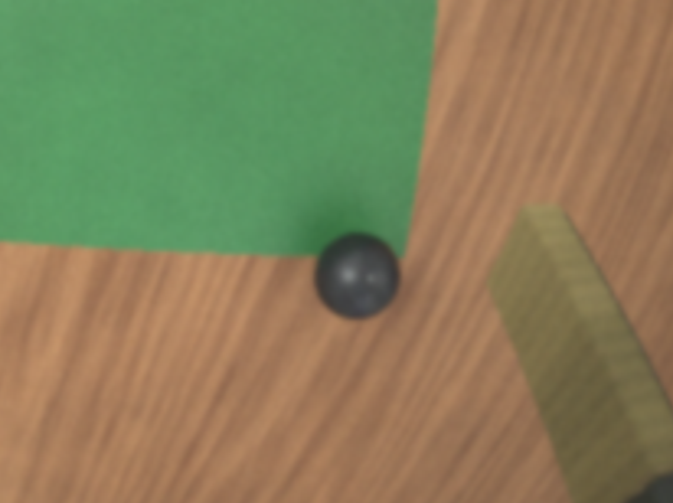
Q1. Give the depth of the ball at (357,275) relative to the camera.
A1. 30.7 cm

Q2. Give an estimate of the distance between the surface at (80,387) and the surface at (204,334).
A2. 7.5 cm

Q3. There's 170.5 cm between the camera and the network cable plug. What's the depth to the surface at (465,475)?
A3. 43.5 cm

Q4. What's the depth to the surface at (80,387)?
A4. 34.4 cm

